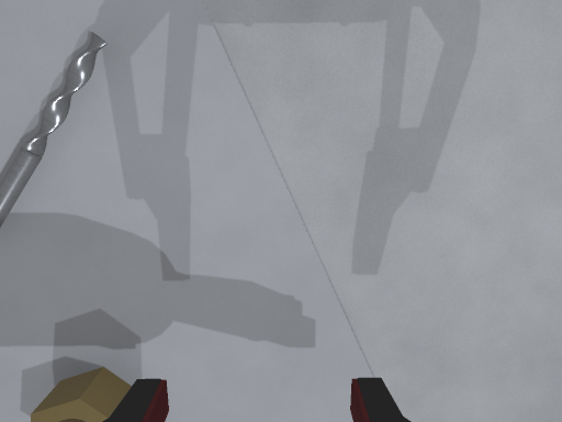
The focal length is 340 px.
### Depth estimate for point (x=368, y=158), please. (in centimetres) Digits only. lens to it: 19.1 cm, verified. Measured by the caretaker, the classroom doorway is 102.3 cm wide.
19.1

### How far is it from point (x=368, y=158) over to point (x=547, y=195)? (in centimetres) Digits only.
10.5

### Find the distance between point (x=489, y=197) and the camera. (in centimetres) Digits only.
19.6

